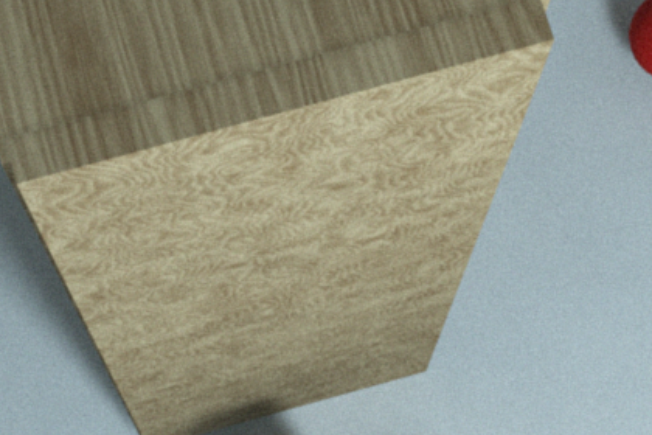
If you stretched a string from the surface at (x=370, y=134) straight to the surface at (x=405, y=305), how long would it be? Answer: ~355mm.
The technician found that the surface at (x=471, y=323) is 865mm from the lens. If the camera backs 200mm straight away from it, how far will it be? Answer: 1065mm.
